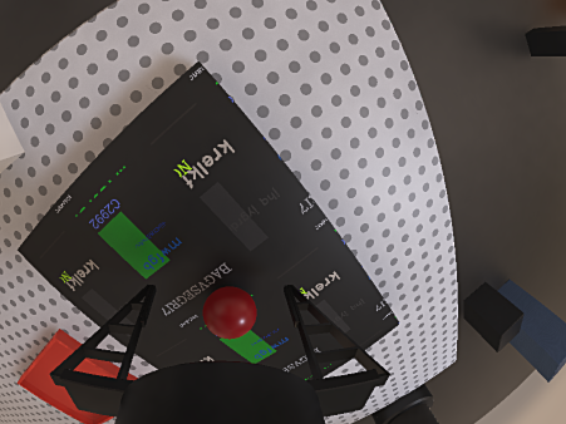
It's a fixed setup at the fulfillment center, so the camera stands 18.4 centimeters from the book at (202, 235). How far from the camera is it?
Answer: 18.4 centimeters
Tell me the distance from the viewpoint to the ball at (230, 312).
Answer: approximately 17.3 centimeters
